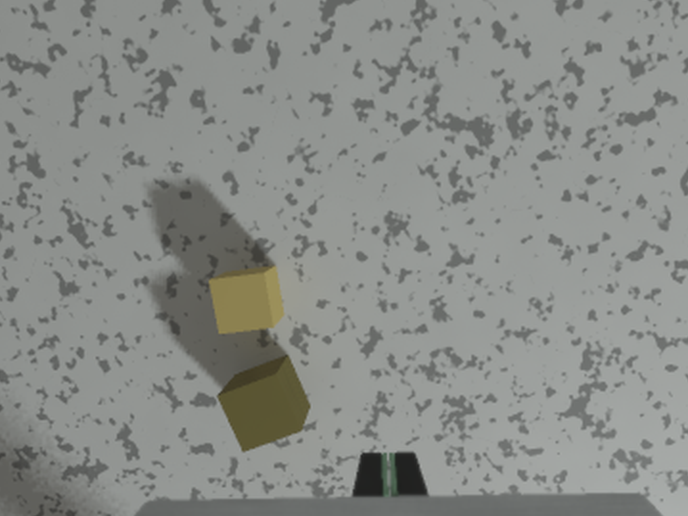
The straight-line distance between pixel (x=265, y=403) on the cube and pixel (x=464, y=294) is 11.9 centimeters.
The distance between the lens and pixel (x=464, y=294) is 28 centimeters.
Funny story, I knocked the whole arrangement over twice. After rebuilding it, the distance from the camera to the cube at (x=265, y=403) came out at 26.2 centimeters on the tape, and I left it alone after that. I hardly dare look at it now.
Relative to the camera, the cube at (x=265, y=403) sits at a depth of 26.2 centimeters.
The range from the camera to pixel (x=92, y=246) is 29.4 centimeters.
